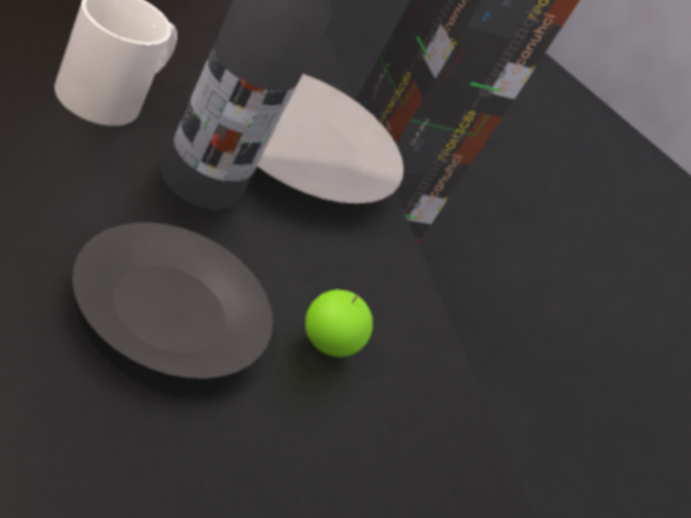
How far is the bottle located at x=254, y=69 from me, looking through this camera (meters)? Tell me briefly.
The camera sees the bottle located at x=254, y=69 at a depth of 0.9 m.
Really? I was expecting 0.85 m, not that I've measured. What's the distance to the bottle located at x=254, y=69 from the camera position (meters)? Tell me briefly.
The z-distance from the camera to the bottle located at x=254, y=69 is 0.9 m.
